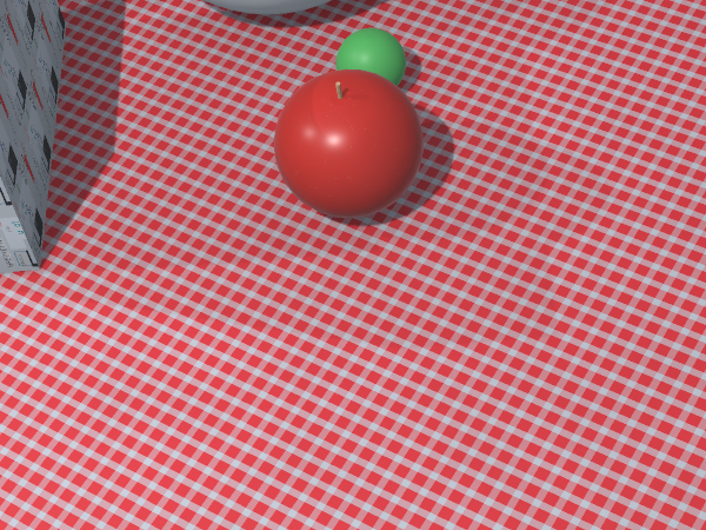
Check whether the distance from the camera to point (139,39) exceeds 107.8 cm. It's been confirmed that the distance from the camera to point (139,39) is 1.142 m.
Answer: Yep
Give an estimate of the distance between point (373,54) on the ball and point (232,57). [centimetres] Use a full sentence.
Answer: The vector from point (373,54) on the ball to point (232,57) has a length of 11.5 cm.
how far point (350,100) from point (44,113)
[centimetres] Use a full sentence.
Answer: The straight-line distance between point (350,100) and point (44,113) is 21.6 cm.
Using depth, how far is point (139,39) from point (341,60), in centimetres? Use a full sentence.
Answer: The 3D distance between point (139,39) and point (341,60) comes to 15.9 cm.
